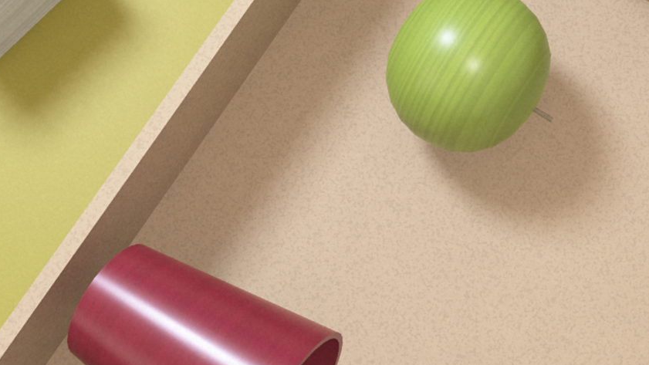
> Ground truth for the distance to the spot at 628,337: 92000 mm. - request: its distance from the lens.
Roughly 637 mm. The 92000 mm figure must have the wrong number or unit.
